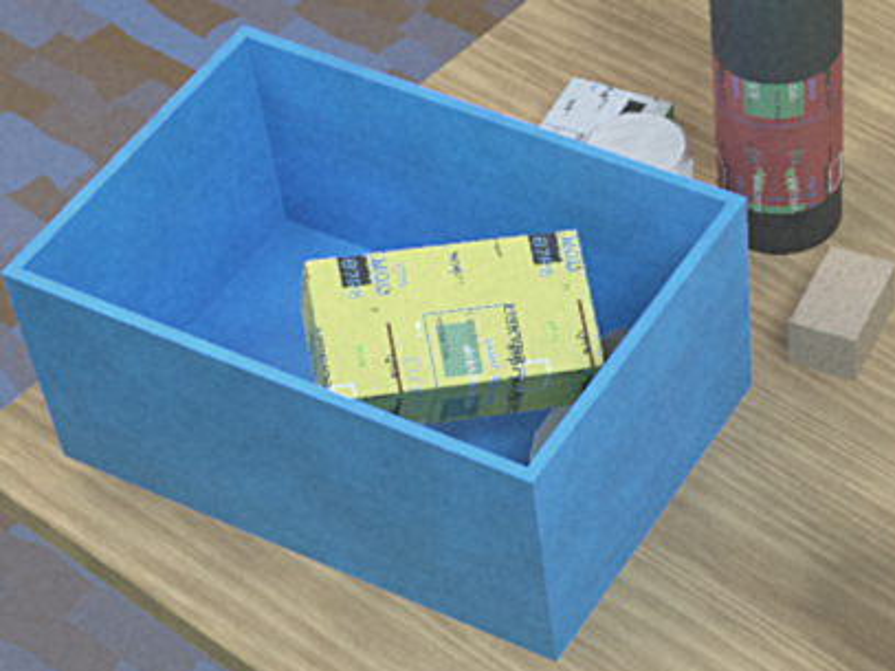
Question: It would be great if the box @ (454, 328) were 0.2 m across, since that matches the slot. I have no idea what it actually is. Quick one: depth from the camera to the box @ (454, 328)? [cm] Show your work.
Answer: Actual span ~ 10.7 cm
Edges: (442, 247), (462, 418)
Span in pixels = sqrt((462 - 442)**2 + (418 - 247)**2) = 172 px
Focal length ~ 2630 px
Distance from the camera = focal length * actual span / span in pixels = 2630 * 10.7 / 172 = 163.6 cm
